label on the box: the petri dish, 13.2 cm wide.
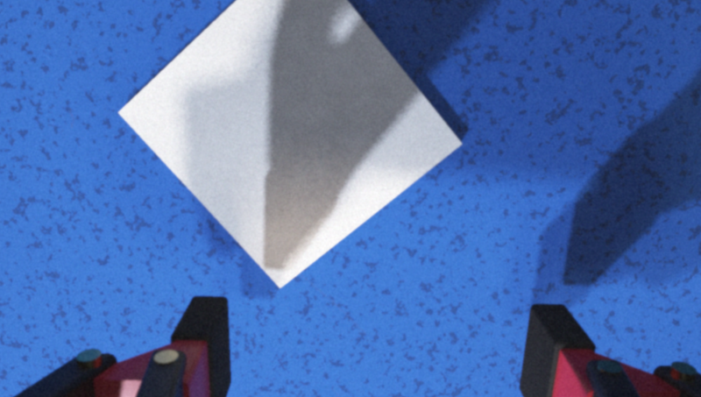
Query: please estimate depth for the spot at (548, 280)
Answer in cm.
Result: approximately 16.2 cm
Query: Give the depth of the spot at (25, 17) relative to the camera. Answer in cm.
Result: approximately 15.1 cm
